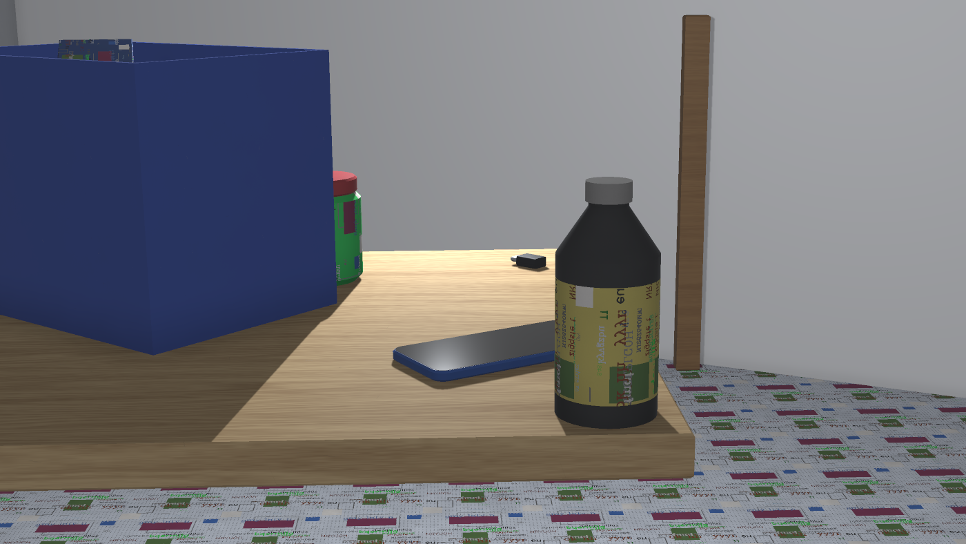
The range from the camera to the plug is 1277 millimetres.
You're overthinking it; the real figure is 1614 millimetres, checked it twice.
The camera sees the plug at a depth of 1614 millimetres.
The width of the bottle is 84 millimetres.
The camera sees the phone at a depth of 1223 millimetres.
